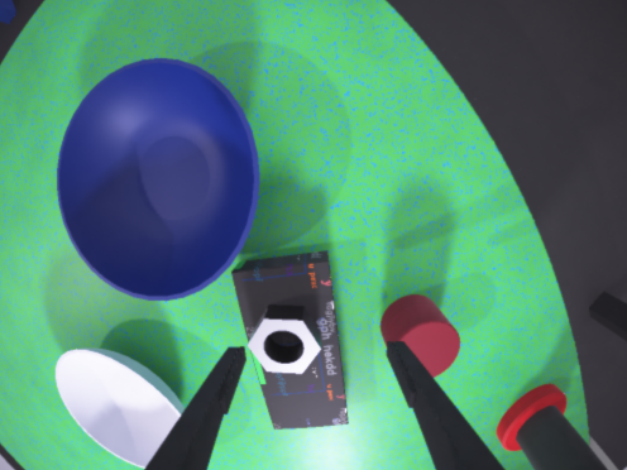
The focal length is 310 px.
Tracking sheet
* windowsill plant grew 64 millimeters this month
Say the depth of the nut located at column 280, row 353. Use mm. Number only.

187

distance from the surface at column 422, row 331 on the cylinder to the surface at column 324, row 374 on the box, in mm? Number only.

77

